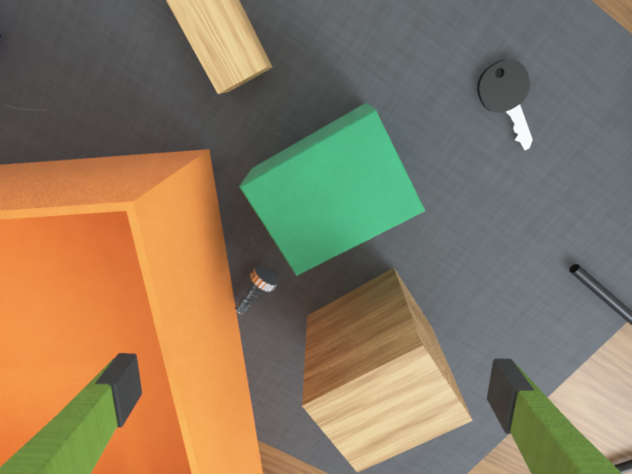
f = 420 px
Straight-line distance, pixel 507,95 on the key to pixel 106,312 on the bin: 0.229m.
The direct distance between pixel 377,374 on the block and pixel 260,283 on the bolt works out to 0.076m.
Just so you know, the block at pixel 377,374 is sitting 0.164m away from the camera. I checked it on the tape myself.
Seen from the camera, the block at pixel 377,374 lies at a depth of 0.164m.
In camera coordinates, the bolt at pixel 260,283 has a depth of 0.21m.
